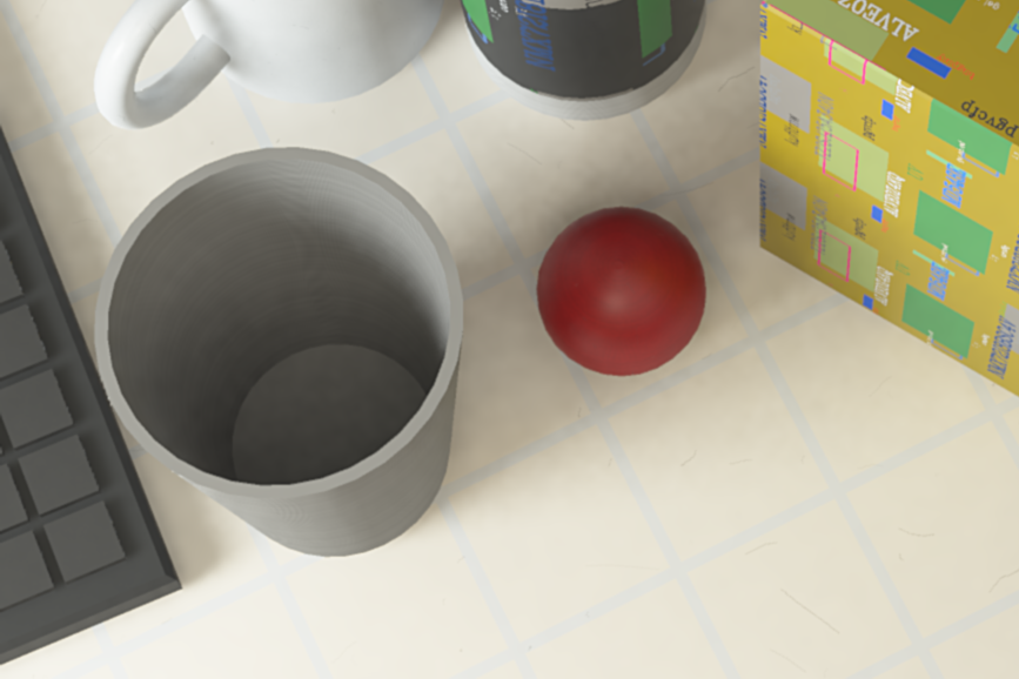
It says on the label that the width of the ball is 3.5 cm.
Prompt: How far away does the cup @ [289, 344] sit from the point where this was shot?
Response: 73.3 cm

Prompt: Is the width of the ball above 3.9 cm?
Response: no

